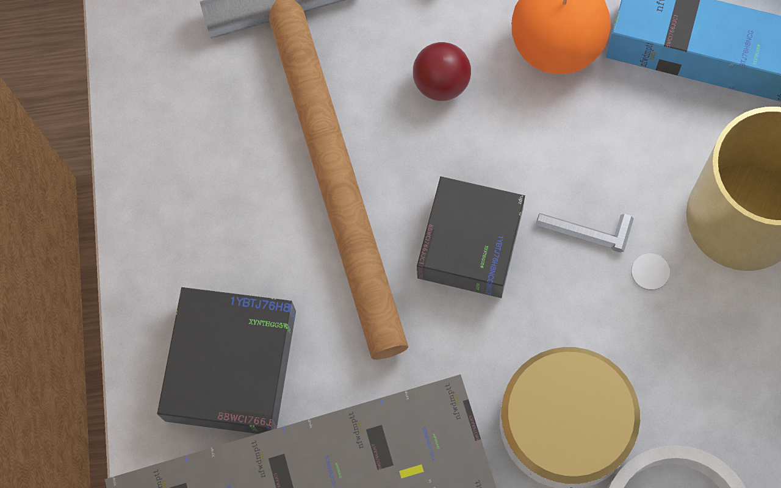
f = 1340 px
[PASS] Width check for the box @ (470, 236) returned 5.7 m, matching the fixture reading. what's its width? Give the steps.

5.7 m can't be right, so I'll go by the picture.
Depth ≈ 86.4 cm
Opposite edges: (427, 226), (513, 247)
Size in the image = √((513 - 427)² + (247 - 226)²) = 89 px
Physical size = depth × size in the image / focal length = 86.4 × 89 / 1340 = 5.7 cm
